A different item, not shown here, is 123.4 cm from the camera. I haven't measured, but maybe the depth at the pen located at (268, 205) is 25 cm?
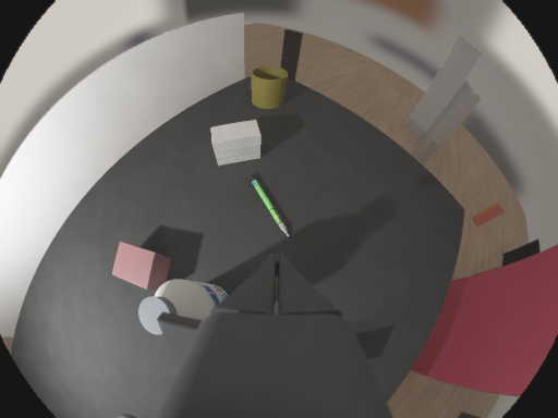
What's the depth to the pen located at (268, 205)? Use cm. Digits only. 32.5
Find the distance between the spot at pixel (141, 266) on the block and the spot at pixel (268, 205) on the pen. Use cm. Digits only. 23
